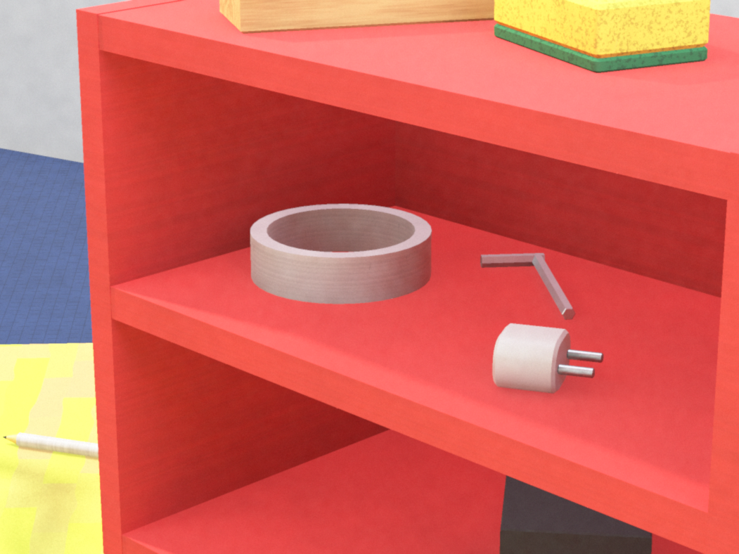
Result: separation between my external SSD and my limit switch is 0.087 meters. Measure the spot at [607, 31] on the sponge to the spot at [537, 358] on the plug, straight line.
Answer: 0.142 meters
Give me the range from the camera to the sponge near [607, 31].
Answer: 0.783 meters
